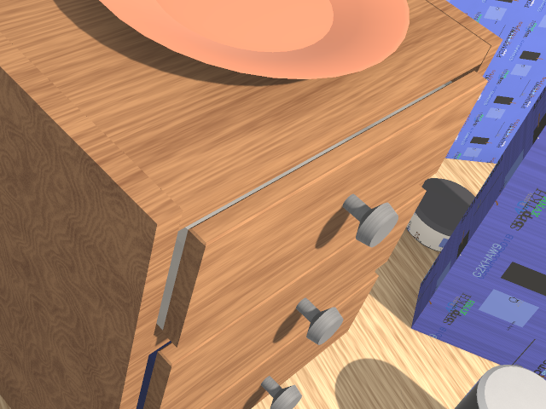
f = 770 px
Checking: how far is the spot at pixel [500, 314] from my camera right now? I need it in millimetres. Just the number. 687
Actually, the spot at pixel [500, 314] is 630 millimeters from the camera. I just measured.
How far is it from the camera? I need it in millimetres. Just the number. 630
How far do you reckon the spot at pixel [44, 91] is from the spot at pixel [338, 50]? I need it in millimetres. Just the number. 146
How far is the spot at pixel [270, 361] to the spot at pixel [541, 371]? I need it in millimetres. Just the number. 277
